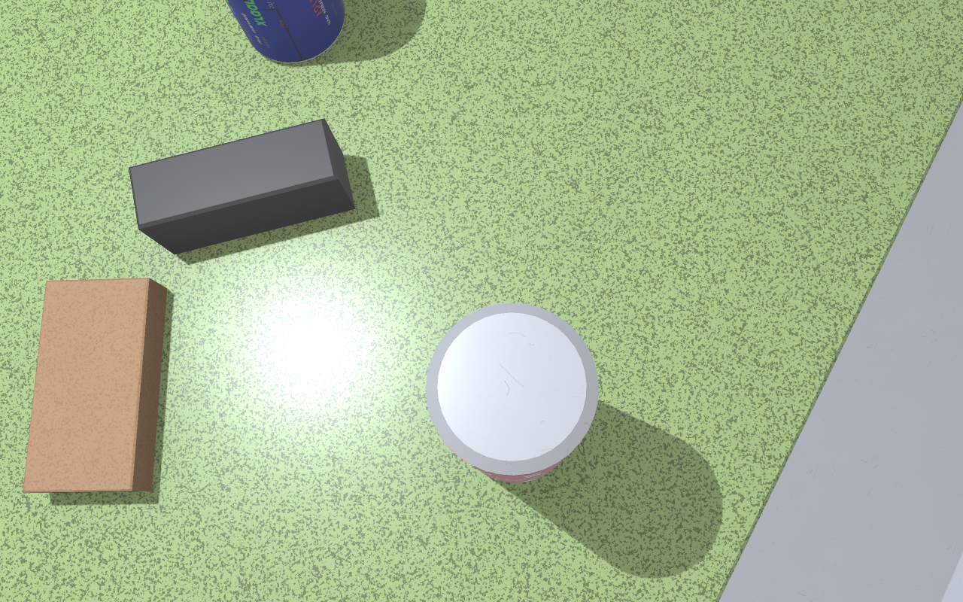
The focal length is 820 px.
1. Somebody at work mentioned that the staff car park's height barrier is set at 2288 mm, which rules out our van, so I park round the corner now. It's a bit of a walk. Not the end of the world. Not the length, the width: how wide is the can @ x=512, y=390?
About 52 mm.
